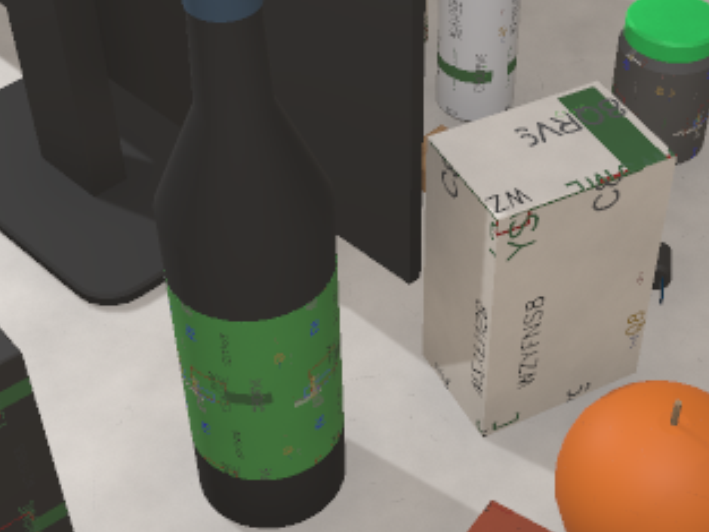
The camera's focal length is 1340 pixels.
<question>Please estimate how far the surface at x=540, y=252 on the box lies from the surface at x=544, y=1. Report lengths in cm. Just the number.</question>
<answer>43</answer>
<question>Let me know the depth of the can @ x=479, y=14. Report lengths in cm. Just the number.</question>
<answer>84.1</answer>
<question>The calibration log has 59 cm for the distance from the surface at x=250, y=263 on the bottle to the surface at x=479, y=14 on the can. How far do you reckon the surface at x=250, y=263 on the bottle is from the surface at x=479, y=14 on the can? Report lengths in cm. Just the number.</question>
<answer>59</answer>
